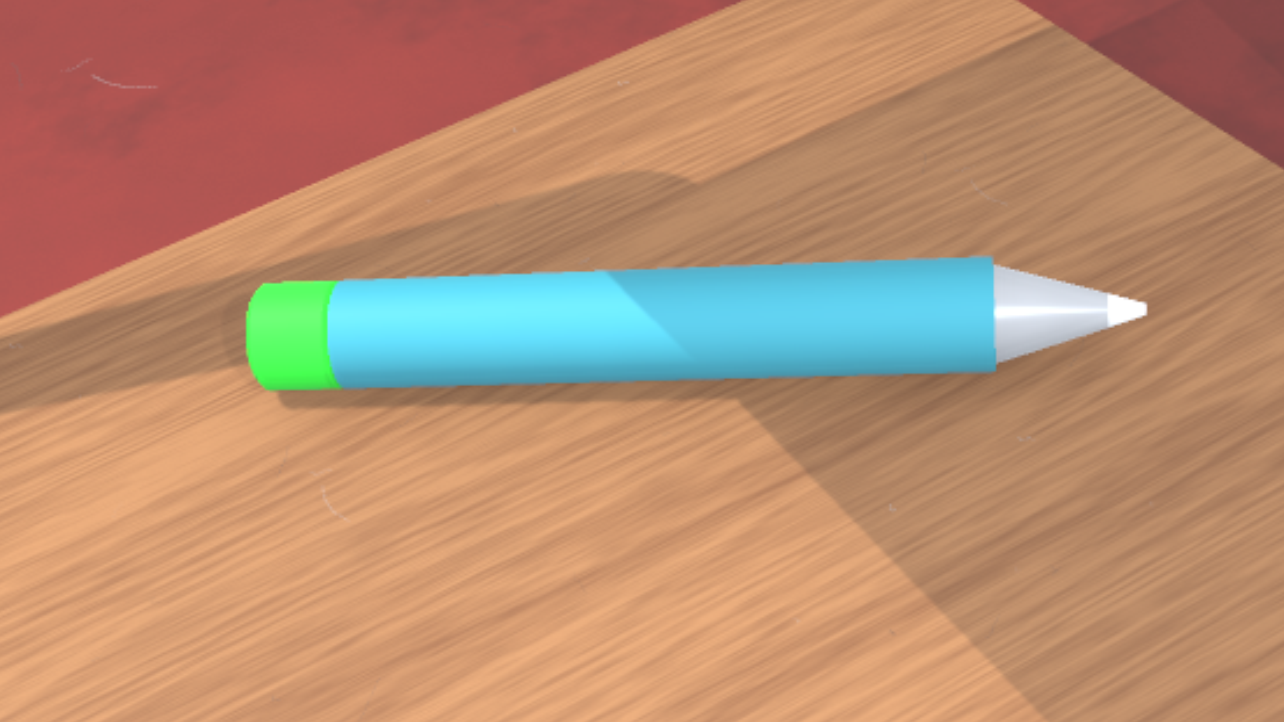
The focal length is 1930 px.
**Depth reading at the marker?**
~298 millimeters

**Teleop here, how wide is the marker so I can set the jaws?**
~17 millimeters

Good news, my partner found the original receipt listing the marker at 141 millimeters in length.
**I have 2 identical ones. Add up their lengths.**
282 millimeters

